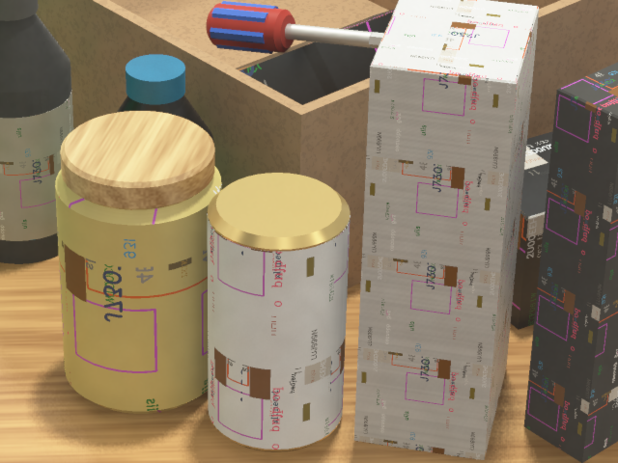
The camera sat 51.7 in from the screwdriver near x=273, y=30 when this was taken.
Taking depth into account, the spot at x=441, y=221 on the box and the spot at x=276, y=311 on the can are 3.7 in apart.
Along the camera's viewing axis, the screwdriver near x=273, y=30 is 51.7 in out.
